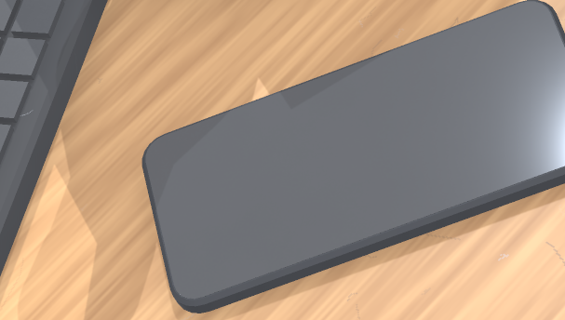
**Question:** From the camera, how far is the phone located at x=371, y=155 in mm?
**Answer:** ~674mm

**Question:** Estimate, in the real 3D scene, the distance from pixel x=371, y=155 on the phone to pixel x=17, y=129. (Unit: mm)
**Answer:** ~134mm

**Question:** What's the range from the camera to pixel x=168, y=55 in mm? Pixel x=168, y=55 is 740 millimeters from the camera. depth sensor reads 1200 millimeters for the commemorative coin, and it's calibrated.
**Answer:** 740mm

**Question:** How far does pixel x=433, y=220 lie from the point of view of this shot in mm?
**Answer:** ~658mm

